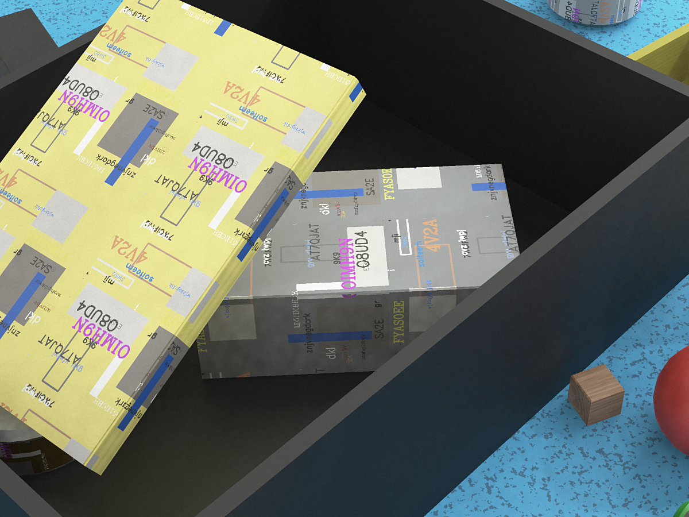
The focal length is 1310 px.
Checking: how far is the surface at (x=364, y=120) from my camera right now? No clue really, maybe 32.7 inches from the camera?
33.9 inches

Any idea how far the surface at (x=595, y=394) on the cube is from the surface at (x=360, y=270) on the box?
5.3 inches

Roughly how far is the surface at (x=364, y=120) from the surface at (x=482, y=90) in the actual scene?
4 inches

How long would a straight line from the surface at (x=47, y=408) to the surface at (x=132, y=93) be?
6.6 inches

